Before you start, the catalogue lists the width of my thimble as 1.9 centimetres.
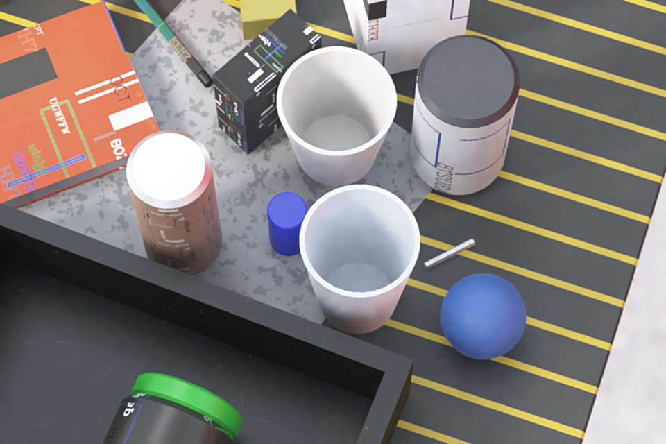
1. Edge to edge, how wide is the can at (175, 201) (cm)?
~5.2 centimetres
